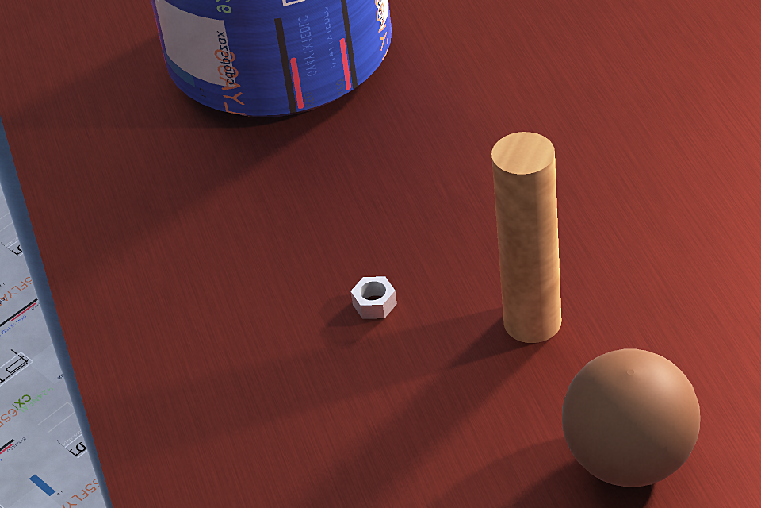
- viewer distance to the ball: 0.53 m
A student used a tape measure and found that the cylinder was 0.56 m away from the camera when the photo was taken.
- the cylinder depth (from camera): 0.56 m
